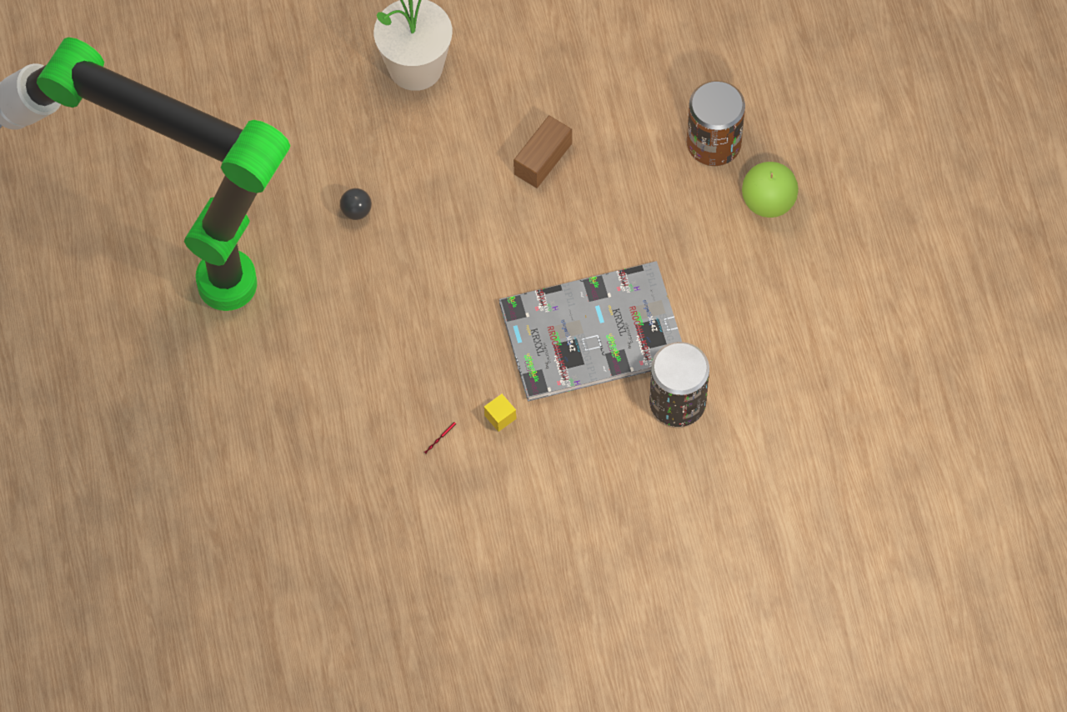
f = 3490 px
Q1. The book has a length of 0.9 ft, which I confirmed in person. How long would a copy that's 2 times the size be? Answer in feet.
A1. 1.8 ft

